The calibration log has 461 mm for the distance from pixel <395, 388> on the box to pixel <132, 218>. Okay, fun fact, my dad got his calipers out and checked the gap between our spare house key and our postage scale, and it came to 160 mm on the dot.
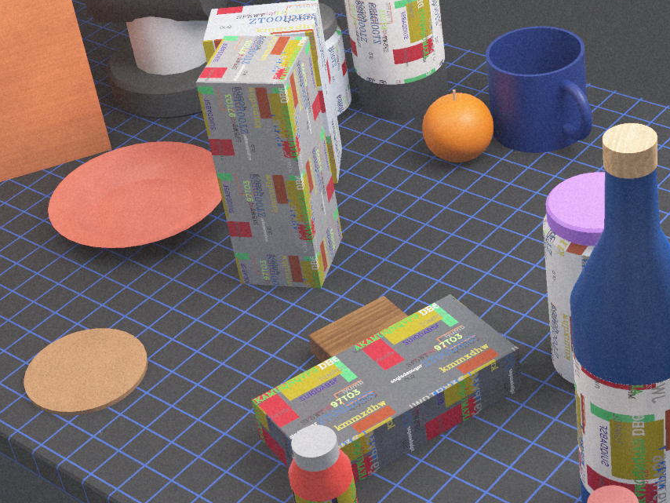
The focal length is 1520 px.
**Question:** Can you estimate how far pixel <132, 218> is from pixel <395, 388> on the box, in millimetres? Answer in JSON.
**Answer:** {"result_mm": 461}

